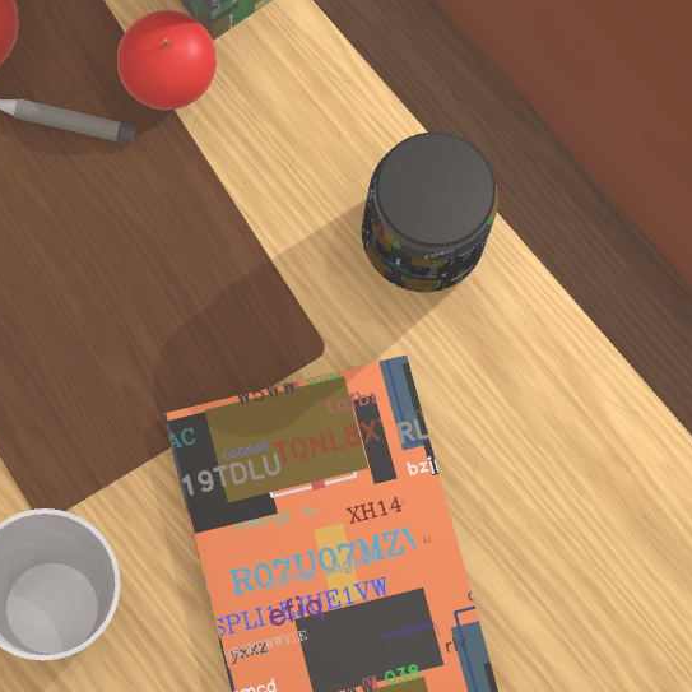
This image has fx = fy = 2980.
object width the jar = 0.08 m.
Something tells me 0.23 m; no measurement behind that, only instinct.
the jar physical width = 0.08 m.
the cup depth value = 1.84 m.
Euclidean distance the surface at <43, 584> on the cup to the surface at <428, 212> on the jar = 0.33 m.
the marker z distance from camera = 1.9 m.
